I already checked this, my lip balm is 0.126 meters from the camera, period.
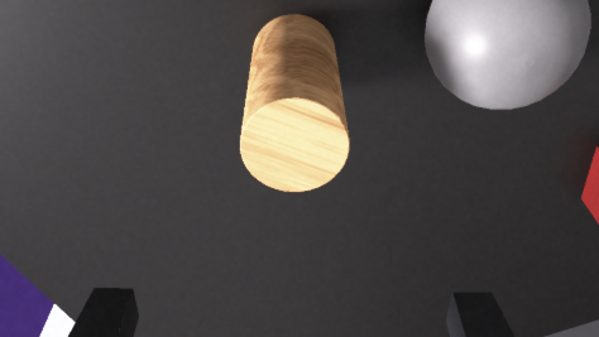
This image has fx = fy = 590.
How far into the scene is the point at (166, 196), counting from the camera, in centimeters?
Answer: 28.1
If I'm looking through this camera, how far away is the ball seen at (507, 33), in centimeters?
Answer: 18.4
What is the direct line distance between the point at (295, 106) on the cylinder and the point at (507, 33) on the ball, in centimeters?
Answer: 7
